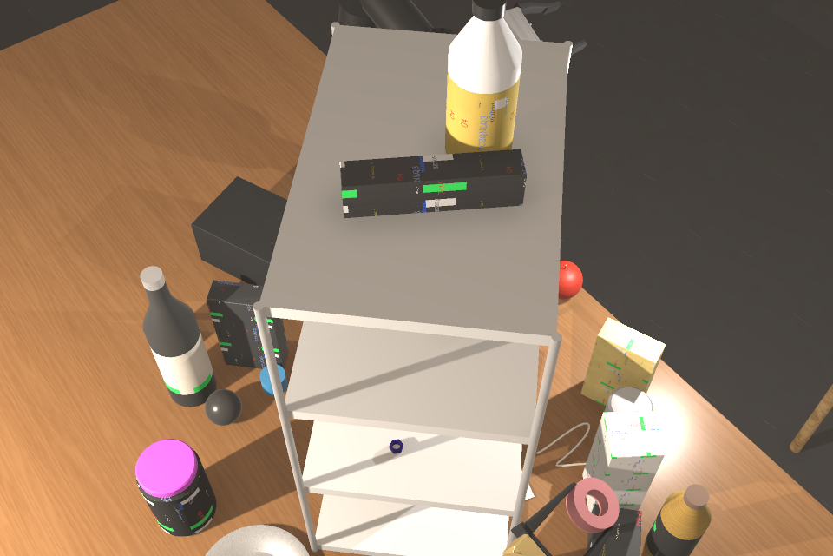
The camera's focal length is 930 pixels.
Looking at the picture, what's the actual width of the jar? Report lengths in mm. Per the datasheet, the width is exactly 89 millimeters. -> 89 millimeters wide.
